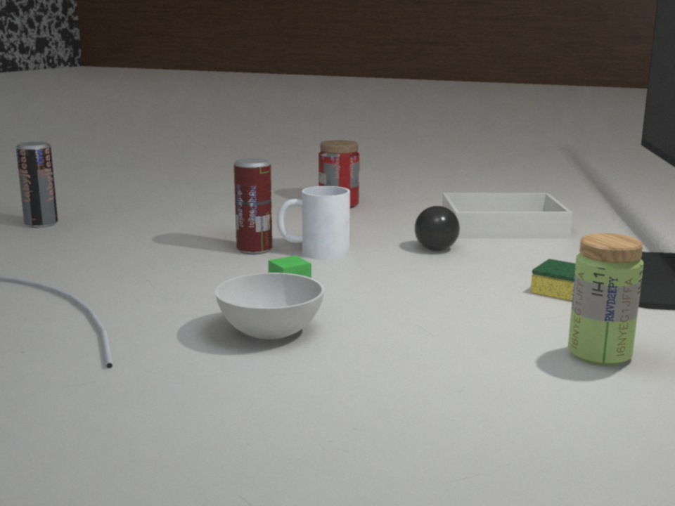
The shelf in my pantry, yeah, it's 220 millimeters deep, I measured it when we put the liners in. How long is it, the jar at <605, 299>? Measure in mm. around 132 millimeters
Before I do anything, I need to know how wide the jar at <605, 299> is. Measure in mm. around 62 millimeters
